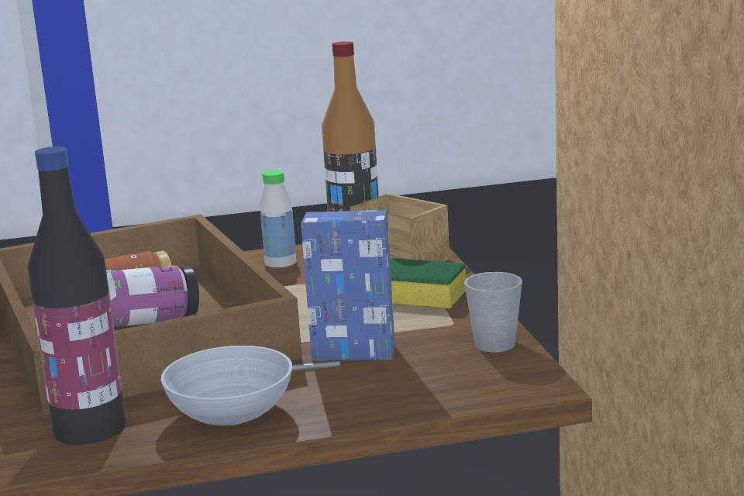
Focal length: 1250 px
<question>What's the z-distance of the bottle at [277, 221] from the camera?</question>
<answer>~1.75 meters</answer>
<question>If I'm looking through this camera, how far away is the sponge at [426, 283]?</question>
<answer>~1.58 meters</answer>
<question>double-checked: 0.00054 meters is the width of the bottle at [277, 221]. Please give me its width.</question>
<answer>About 0.04 meters, going by the photo. Is 0.00054 meters a typo?</answer>
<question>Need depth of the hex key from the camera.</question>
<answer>~1.43 meters</answer>
